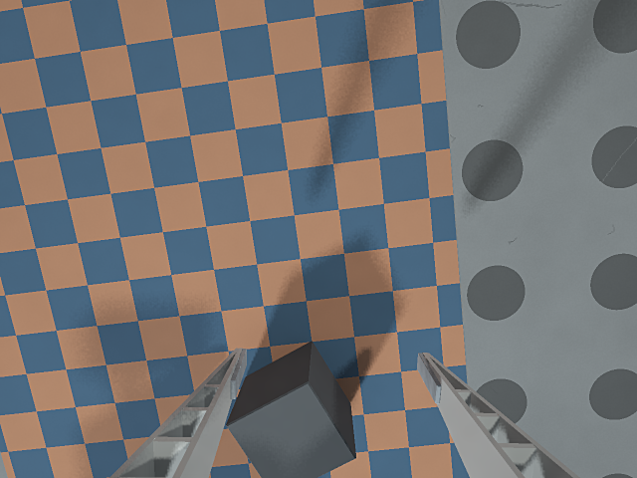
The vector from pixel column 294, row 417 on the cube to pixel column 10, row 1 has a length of 21.7 centimetres.
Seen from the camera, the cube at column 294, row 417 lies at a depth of 15.3 centimetres.
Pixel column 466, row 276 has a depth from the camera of 18.2 centimetres.
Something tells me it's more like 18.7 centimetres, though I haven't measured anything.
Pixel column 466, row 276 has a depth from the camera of 18.2 centimetres.
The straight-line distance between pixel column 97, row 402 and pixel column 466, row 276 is 19.8 centimetres.
